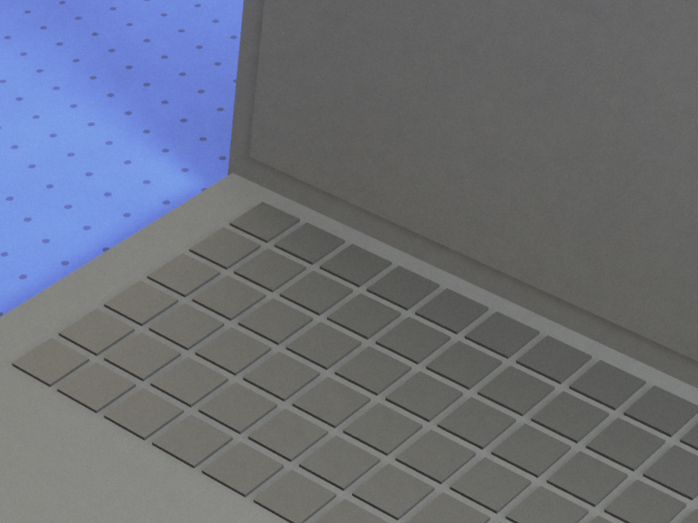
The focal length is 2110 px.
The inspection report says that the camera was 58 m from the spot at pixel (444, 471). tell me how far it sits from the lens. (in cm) Roughly 58.2 cm. The 58 m figure must have the wrong number or unit.
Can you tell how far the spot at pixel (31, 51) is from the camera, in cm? roughly 79.9 cm
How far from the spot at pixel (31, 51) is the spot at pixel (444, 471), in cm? roughly 29.5 cm
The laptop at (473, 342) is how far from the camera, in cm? roughly 63.1 cm
